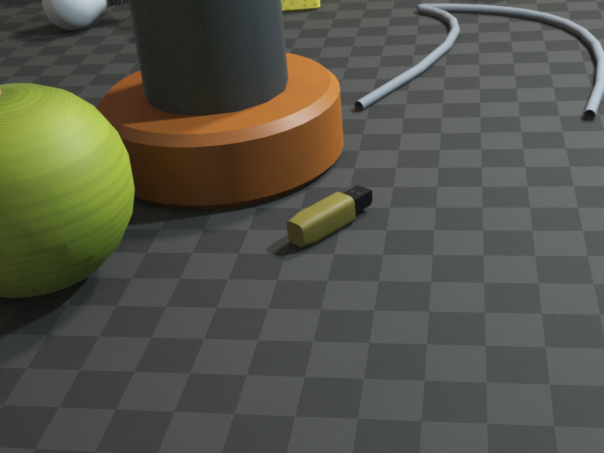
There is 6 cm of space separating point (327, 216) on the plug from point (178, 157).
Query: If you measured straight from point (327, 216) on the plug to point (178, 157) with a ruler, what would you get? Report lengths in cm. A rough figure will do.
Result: 6 cm
